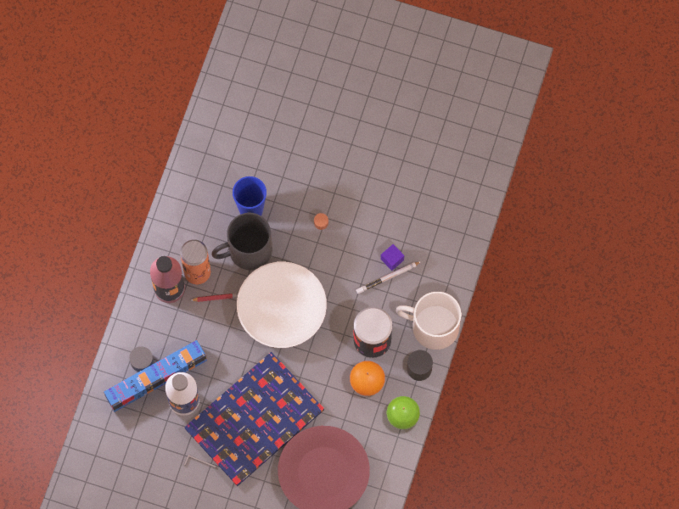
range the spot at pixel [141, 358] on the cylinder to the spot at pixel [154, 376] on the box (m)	0.05
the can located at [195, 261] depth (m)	5.13
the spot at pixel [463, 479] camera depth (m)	5.76
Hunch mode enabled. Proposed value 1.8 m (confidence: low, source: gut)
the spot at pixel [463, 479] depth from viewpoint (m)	5.76
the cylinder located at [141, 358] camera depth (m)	5.18
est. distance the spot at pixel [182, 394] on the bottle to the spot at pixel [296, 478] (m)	0.28
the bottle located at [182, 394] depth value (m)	5.06
